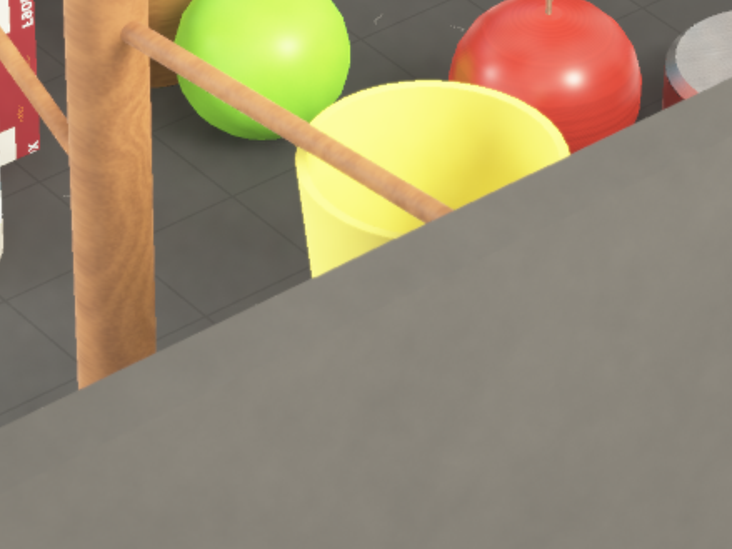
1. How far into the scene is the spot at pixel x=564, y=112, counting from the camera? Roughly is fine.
161 cm from the camera.
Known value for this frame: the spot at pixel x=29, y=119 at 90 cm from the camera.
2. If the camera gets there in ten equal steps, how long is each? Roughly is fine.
That would be 9 cm.
